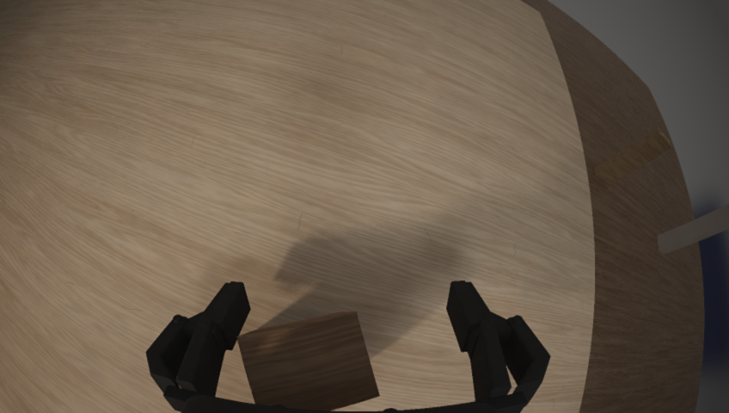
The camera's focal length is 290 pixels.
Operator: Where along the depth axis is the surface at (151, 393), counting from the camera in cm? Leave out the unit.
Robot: 12.8
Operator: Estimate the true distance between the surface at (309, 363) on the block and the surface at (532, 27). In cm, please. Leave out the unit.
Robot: 60.3
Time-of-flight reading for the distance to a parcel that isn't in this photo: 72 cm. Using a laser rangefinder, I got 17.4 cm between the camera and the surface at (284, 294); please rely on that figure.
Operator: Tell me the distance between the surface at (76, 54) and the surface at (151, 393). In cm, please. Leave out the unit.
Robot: 37.3
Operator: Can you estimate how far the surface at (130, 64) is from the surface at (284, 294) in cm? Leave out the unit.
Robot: 27.5
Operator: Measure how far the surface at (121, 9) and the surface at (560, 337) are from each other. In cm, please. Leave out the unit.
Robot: 62.6
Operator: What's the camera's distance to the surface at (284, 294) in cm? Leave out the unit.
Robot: 17.4
